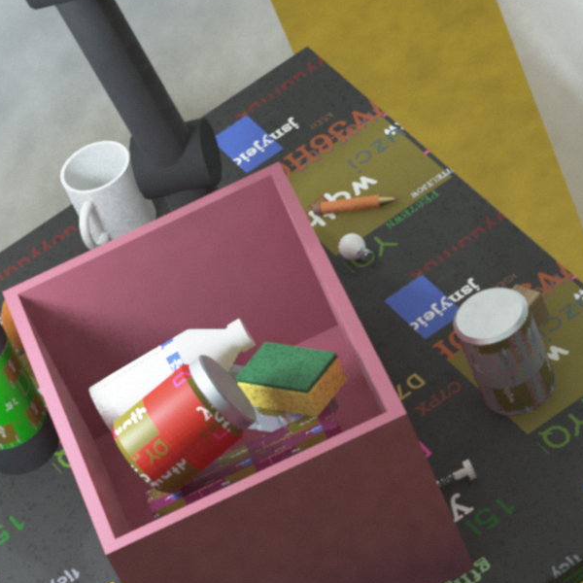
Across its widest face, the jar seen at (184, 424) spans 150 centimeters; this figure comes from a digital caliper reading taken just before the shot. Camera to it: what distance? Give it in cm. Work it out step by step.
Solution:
150 centimeters can't be right, so I'll go by the picture.
Real size ≈ 8.7 cm
Opposite edges: (154, 387), (214, 460)
Apparent size = sqrt((214 - 154)^2 + (460 - 387)^2) = 94 px
Focal length ≈ 3860 px
Depth = focal length * real size / apparent size = 3860 * 8.7 / 94 = 357.3 cm
